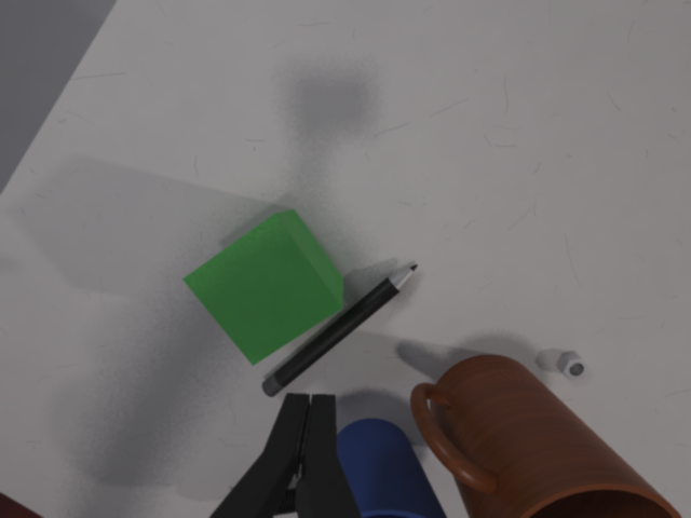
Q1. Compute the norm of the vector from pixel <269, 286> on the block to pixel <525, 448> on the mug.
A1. 14.6 centimeters.

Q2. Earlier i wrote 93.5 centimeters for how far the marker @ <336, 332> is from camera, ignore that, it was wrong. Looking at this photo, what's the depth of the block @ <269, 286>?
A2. 15.5 centimeters.

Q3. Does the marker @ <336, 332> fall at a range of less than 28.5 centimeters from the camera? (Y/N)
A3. Y.

